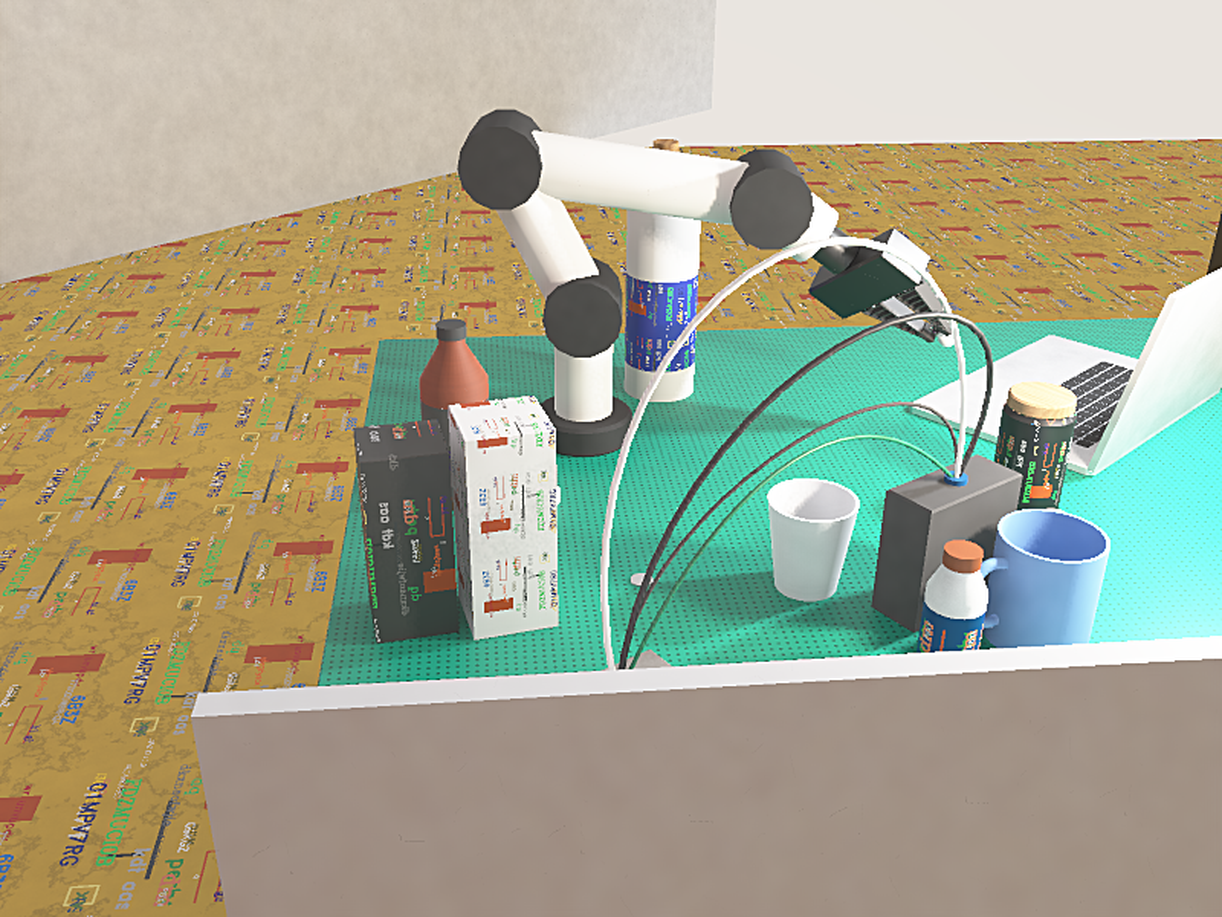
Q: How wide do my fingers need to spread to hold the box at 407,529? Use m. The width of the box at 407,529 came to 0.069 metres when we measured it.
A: 0.069 metres.
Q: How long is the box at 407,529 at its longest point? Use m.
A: About 0.176 metres.
